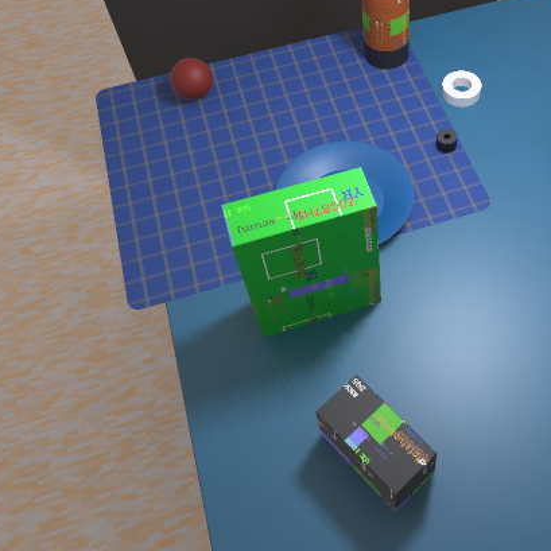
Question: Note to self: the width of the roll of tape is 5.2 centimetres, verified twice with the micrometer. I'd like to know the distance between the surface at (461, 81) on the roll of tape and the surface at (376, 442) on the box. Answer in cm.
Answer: About 54.6 centimetres

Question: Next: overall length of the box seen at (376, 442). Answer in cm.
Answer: About 11.9 centimetres

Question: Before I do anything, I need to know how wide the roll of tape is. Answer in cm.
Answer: 5.2 centimetres

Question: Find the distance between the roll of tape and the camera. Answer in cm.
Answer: About 103.4 centimetres

